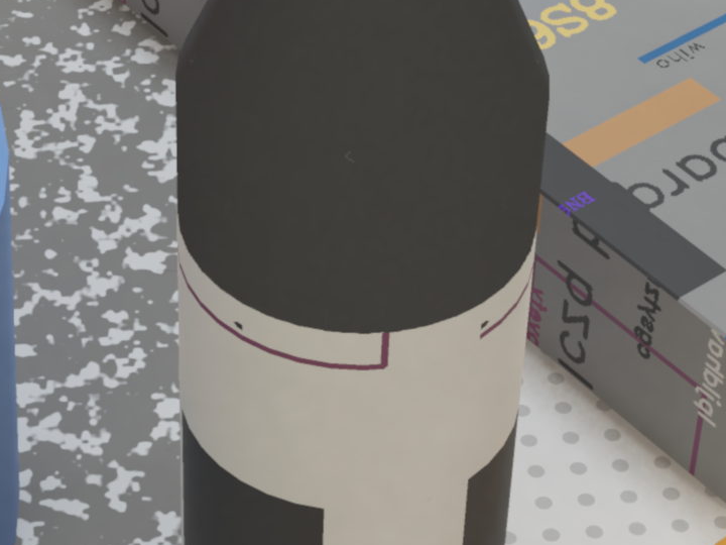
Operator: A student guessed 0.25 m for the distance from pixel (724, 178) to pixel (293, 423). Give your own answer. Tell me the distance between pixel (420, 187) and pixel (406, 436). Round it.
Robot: 0.07 m
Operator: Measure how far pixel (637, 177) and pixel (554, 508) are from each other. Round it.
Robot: 0.09 m
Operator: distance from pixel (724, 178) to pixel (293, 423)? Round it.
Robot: 0.21 m
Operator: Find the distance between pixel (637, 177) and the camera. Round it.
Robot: 0.75 m
